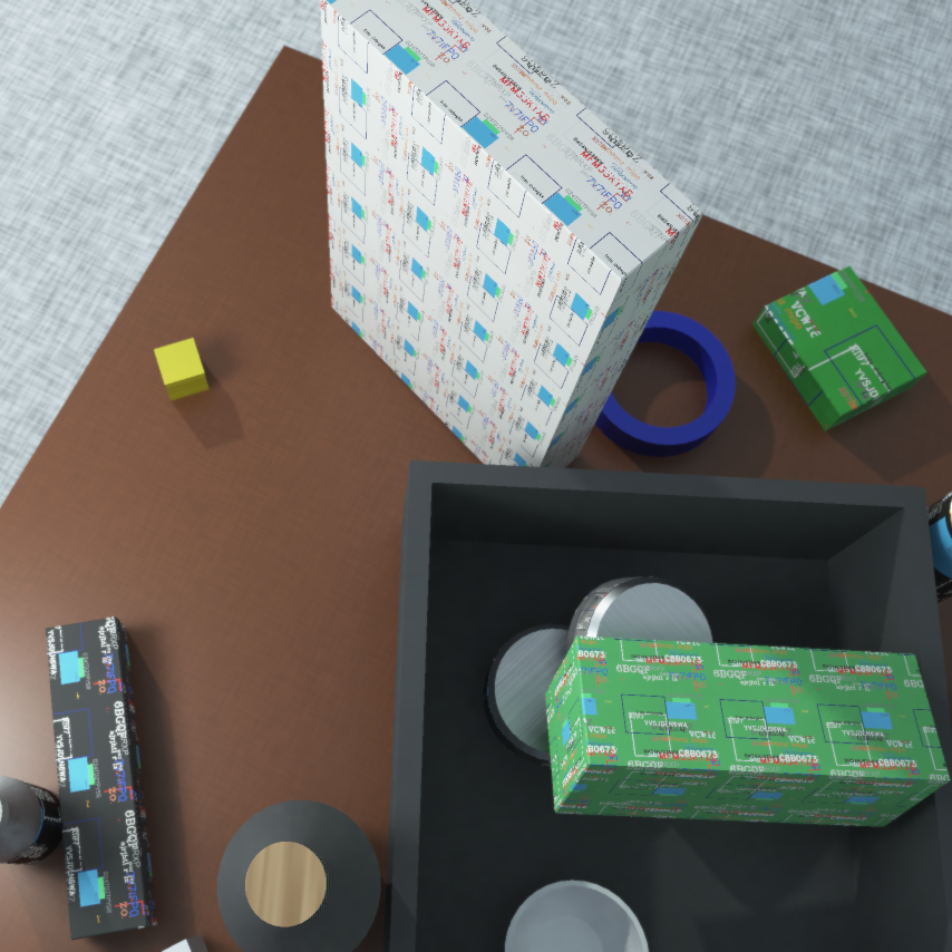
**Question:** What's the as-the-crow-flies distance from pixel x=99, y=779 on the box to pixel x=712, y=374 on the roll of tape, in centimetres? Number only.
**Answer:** 48.8

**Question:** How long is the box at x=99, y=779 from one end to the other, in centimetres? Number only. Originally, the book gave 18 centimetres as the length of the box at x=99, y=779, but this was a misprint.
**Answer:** 18.4

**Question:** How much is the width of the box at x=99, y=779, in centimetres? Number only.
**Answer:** 5

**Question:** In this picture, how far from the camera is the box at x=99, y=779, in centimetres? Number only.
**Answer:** 70.5

